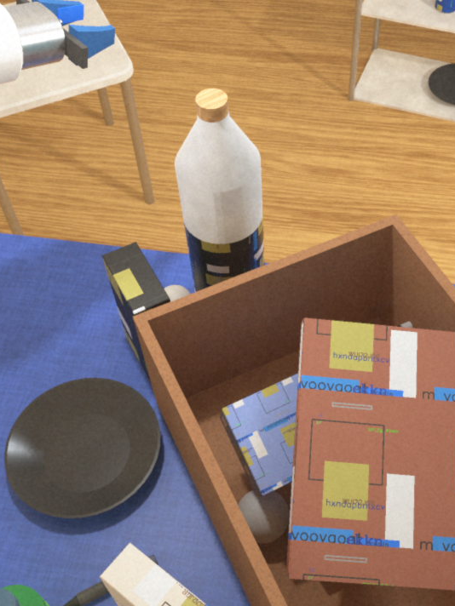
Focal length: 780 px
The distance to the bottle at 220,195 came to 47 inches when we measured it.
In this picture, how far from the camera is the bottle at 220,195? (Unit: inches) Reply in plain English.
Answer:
Along the camera's viewing axis, the bottle at 220,195 is 47 inches out.
